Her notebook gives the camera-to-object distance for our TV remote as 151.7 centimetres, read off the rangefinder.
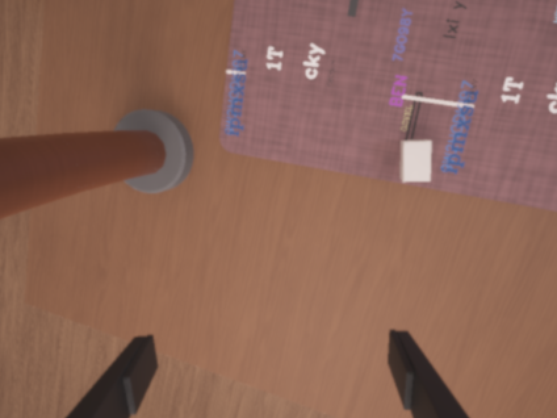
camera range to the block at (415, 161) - 34.2 centimetres.
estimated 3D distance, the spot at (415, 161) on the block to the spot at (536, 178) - 11.8 centimetres.
